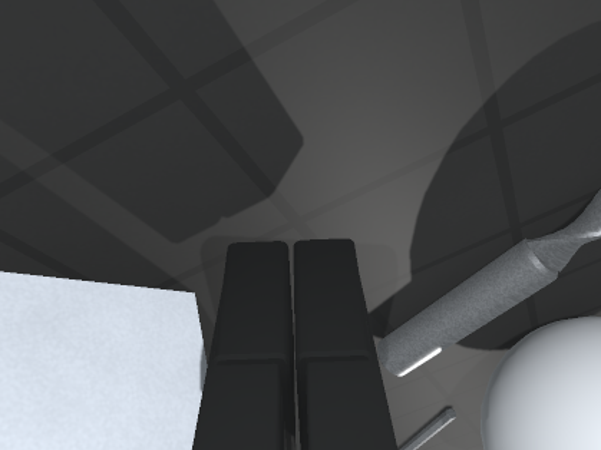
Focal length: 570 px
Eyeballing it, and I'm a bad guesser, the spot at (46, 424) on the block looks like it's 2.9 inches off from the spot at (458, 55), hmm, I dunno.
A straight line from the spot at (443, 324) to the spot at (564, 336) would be 1.8 inches long.
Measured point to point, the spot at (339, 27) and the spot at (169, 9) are 0.8 inches apart.
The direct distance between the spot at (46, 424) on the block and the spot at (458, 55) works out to 3.1 inches.
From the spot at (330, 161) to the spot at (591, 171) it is 2.2 inches.
